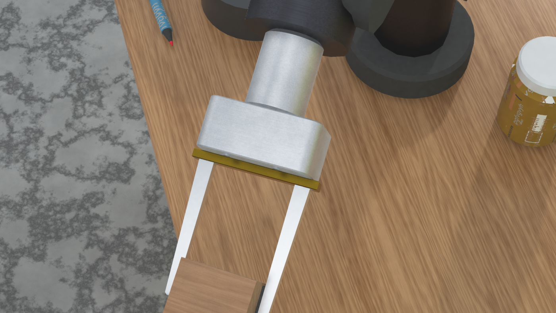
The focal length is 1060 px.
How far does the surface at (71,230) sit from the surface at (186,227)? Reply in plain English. approx 102 centimeters
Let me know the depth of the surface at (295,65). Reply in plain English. I'd say 69.2 centimeters.
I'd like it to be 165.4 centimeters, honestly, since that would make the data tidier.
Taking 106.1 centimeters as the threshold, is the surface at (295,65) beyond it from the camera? No.
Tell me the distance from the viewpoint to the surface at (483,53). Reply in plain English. 106.2 centimeters, roughly.
